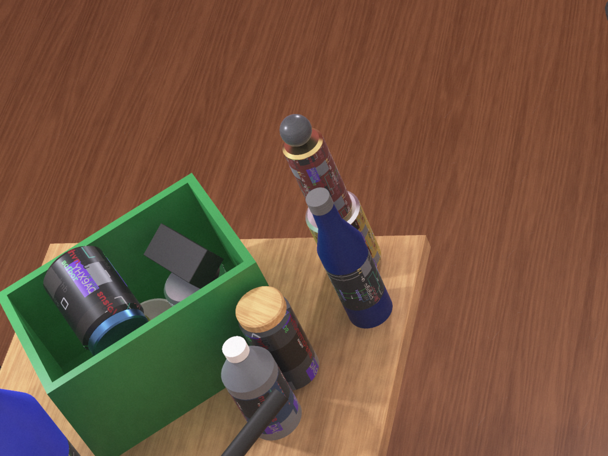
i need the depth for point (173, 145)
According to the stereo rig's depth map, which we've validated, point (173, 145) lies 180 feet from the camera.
About 11.9 feet, going by the photo. Is 180 feet a typo?
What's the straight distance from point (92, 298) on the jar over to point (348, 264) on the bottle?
Close to 1 foot.
